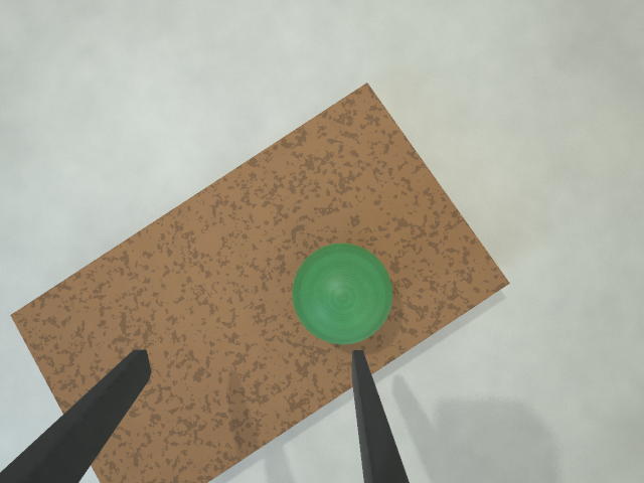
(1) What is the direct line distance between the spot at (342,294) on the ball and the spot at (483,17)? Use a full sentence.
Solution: The straight-line distance between the spot at (342,294) on the ball and the spot at (483,17) is 7.3 in.
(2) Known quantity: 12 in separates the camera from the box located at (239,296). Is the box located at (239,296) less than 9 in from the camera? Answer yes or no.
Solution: No
